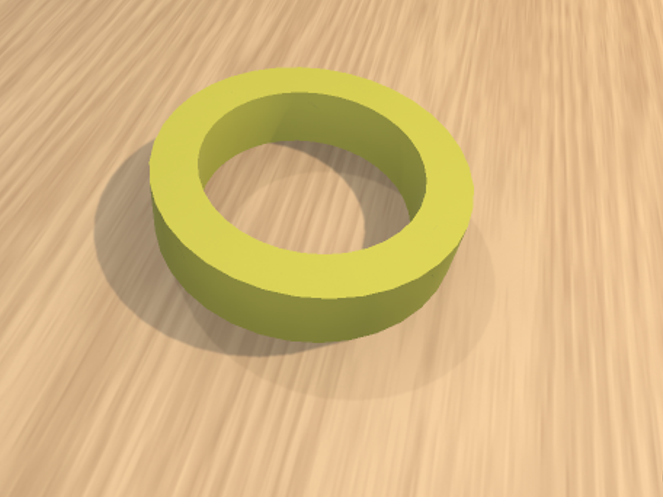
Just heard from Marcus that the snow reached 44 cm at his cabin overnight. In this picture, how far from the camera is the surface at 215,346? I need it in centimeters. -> 19
